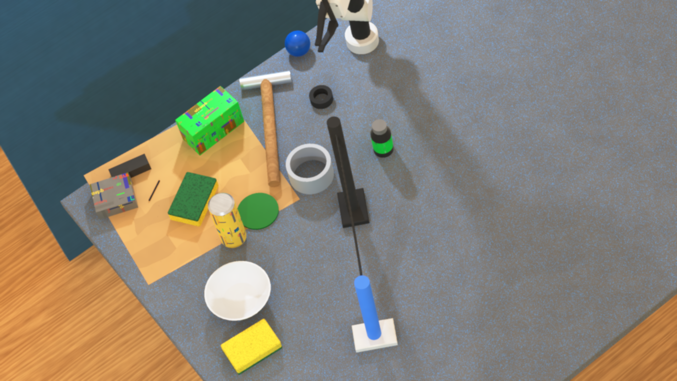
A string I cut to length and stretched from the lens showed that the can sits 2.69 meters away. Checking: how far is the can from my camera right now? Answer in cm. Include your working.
Distance from the camera = 269.0 cm (given)
There's nothing to calculate: the depth is 269.0 cm.
